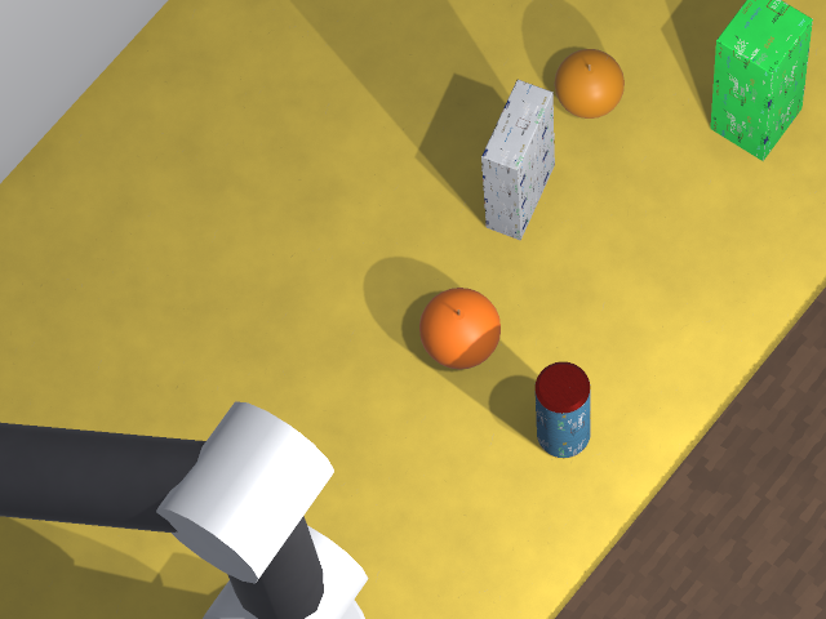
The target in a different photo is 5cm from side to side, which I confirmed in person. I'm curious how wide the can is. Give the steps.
Distance ≈ 354.4 cm
Edge pixels: (535, 410), (590, 408)
Size in pixels = √((590 - 535)² + (410 - 408)²) = 55 px
Focal length ≈ 3700 px
Actual size = distance · size in pixels / focal length = 354.4 · 55 / 3700 = 5.3 cm
